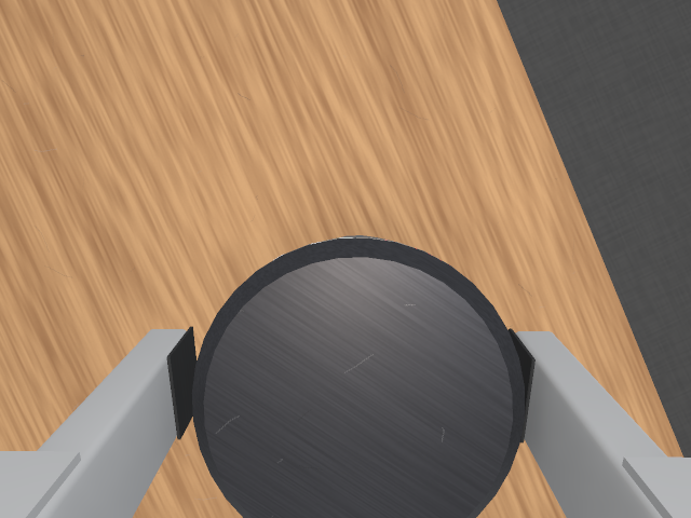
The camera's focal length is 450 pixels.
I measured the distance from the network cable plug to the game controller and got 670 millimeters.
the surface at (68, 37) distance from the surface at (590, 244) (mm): 250
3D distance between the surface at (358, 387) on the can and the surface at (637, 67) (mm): 195
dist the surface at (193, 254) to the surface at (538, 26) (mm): 182
